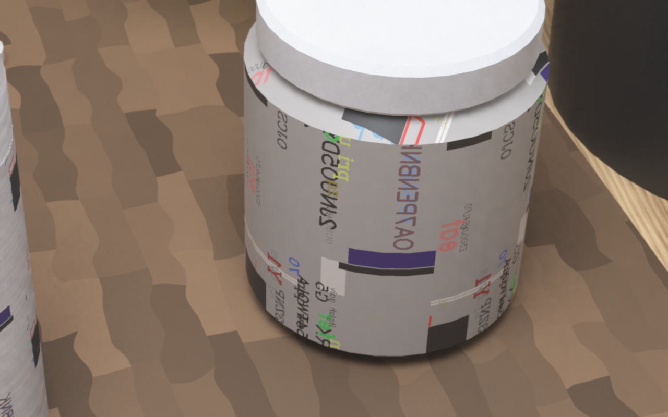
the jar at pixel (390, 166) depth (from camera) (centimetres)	37.5
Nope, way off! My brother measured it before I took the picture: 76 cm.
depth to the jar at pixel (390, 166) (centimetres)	76
